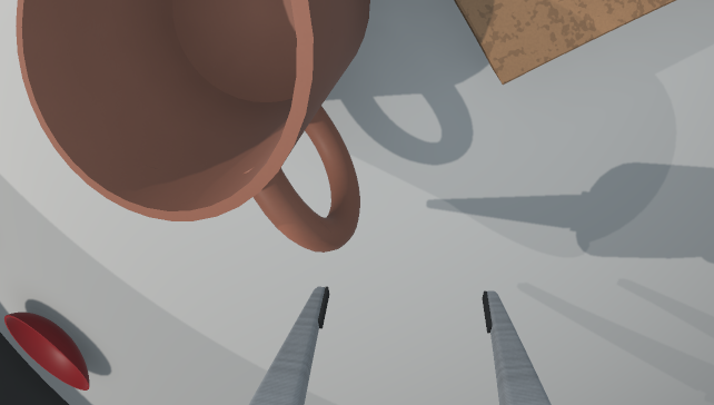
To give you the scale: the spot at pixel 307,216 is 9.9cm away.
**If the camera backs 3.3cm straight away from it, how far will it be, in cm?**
That would be 13.2cm.

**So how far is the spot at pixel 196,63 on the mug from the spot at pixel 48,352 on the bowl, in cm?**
It comes to 42.2cm.

